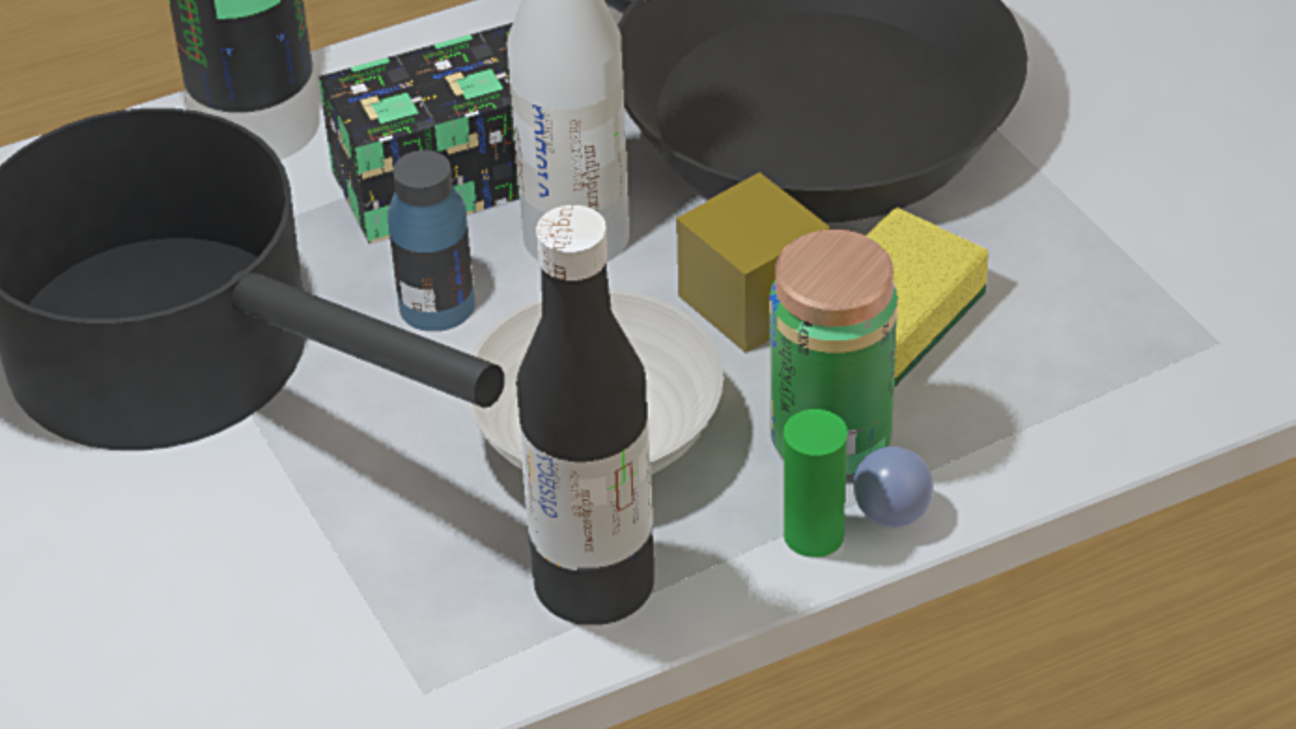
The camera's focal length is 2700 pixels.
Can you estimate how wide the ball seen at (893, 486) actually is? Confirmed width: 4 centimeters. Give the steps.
Actual span ≈ 4.0 cm (from the question)
Answer: 4.0 cm
